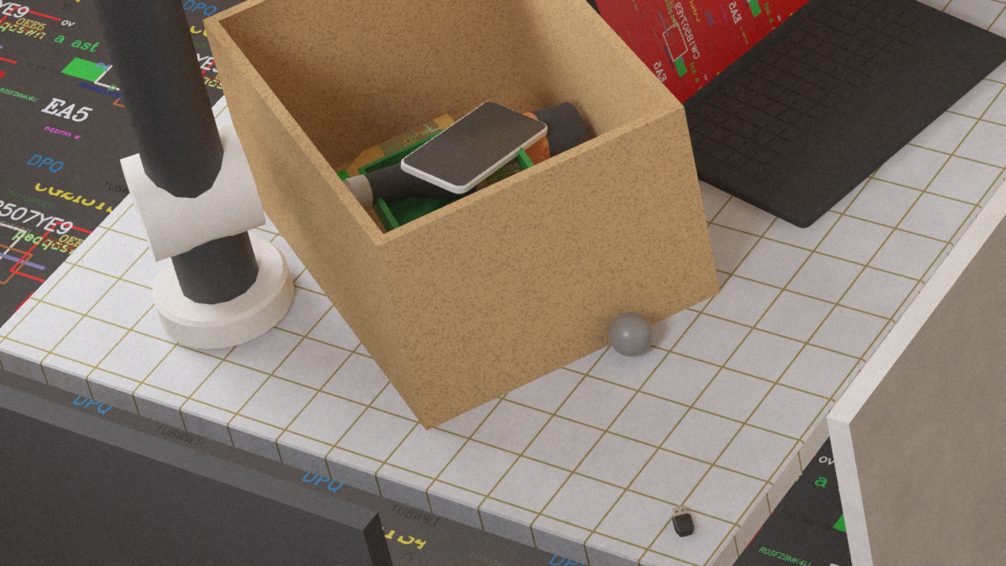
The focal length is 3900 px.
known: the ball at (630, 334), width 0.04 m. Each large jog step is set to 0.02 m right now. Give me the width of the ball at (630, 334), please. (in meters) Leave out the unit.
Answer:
0.04
